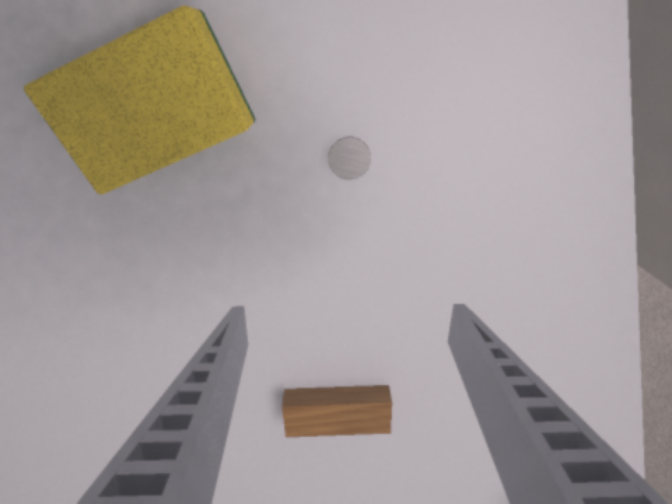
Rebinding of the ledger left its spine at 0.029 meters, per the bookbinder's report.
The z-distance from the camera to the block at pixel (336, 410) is 0.301 meters.
